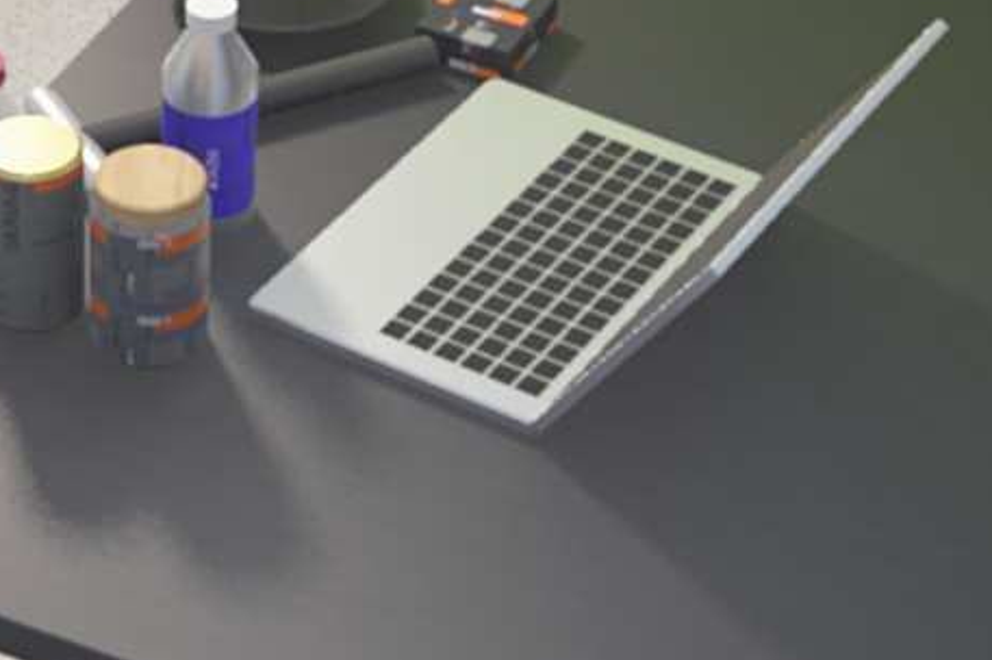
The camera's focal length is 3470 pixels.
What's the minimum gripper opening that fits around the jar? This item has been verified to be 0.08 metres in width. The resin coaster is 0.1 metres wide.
It's 0.08 metres, as stated.
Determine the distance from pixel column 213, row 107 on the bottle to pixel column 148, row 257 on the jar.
Straight line: 0.16 metres.
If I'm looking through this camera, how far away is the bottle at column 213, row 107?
The camera is 2.43 metres from the bottle at column 213, row 107.
